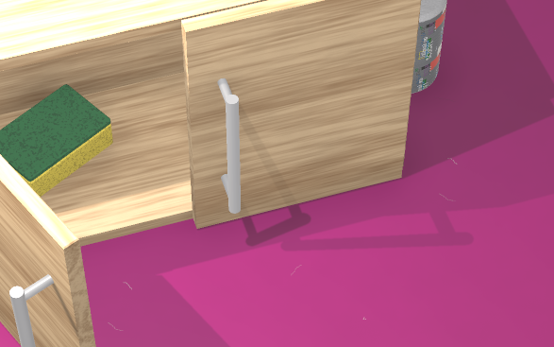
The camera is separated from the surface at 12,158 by 5 ft.
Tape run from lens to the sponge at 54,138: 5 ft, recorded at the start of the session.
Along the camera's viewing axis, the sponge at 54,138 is 5 ft out.
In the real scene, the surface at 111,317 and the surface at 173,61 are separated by 1 ft, point to point.
